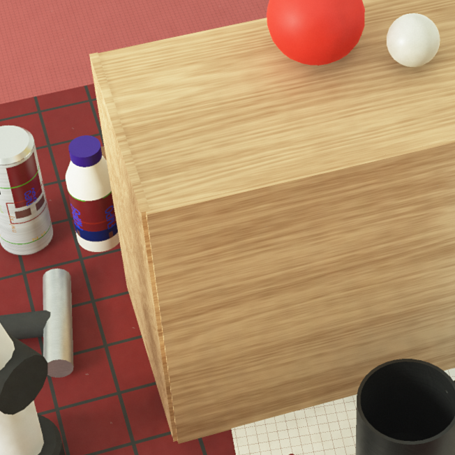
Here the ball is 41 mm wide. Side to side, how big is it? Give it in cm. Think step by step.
True span = 4.1 cm, as given
No estimate is needed, so the answer is 4.1 cm.
